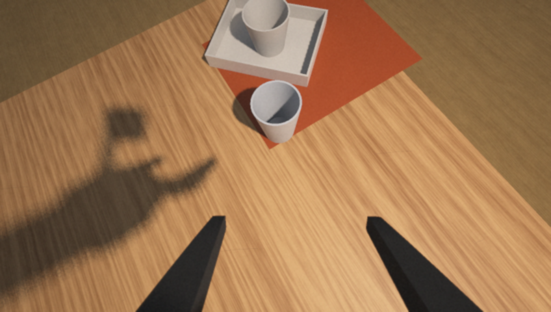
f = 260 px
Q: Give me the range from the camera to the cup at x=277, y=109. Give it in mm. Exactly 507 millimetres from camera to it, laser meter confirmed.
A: 507 millimetres
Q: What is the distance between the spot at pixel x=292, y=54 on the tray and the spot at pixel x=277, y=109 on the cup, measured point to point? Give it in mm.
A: 156 millimetres
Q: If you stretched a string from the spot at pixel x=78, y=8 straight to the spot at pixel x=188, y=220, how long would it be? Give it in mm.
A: 2265 millimetres
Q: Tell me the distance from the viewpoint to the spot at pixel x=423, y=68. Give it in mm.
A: 1556 millimetres
